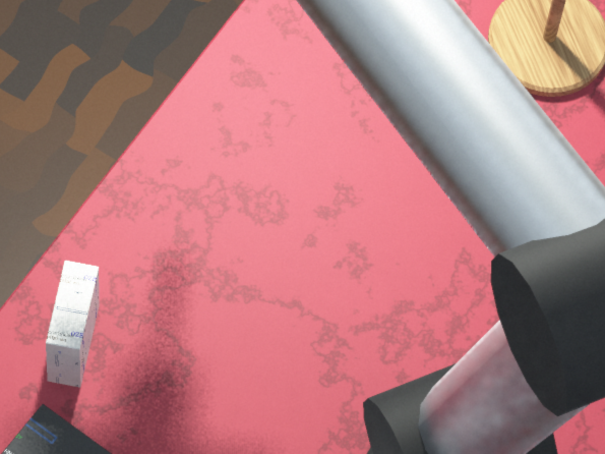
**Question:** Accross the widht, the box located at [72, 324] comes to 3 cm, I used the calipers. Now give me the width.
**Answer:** 3 cm

